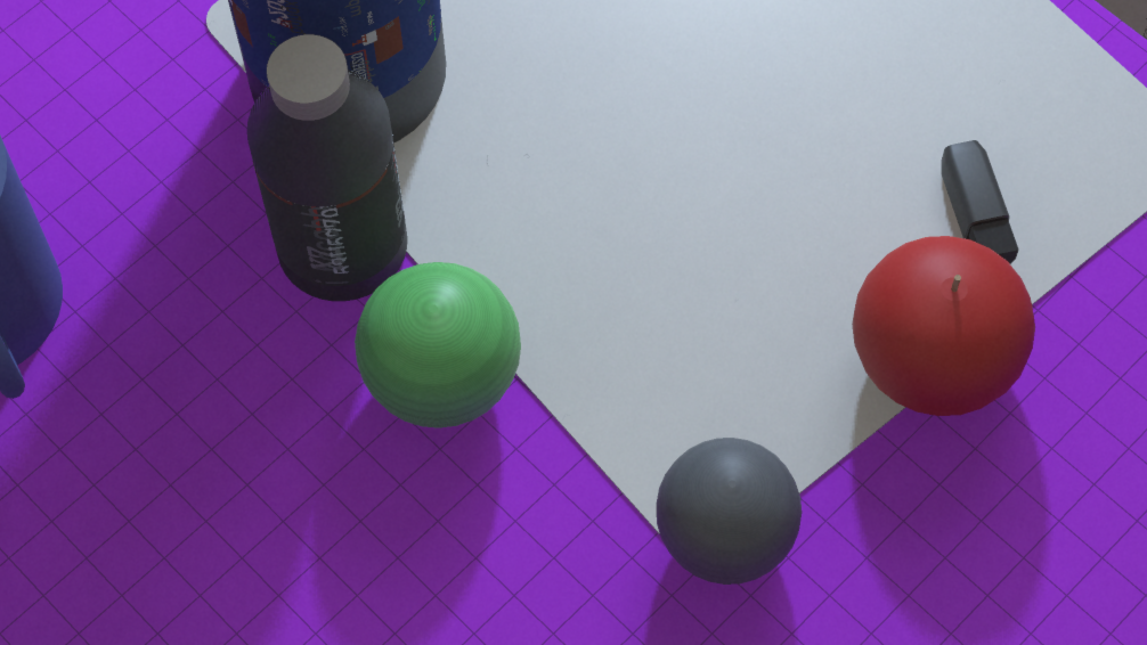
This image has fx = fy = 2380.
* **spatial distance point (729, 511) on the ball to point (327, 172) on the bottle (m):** 0.2
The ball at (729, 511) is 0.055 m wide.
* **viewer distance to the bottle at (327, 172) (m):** 0.907
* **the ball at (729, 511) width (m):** 0.055
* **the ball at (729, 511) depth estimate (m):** 0.894
